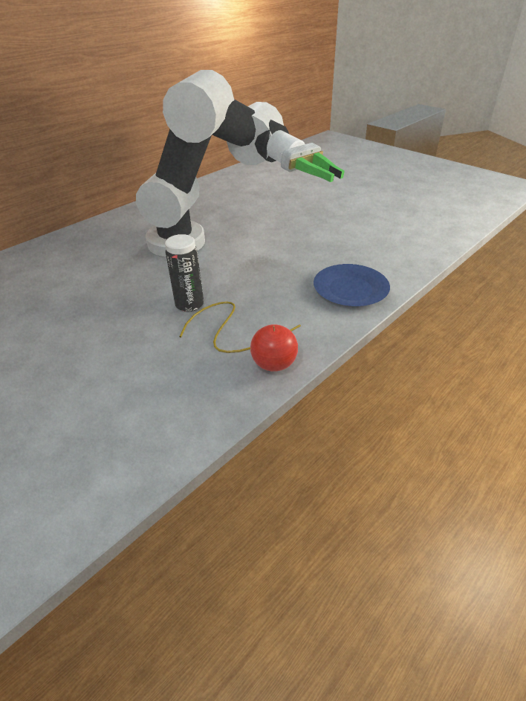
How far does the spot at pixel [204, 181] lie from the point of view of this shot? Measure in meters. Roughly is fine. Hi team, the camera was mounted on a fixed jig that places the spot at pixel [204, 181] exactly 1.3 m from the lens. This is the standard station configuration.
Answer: 1.3
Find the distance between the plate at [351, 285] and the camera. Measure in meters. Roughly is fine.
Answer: 0.89
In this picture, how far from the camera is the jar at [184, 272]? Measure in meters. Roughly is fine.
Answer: 0.78
